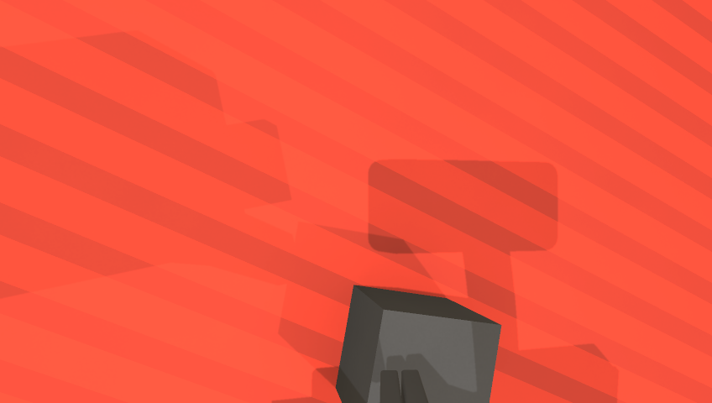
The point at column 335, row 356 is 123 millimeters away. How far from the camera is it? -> 123 millimeters, going by the figure you gave.
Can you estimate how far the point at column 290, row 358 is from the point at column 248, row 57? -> 85 millimeters
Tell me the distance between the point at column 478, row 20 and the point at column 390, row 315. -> It comes to 96 millimeters.
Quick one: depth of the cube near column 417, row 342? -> The depth is 97 millimeters.
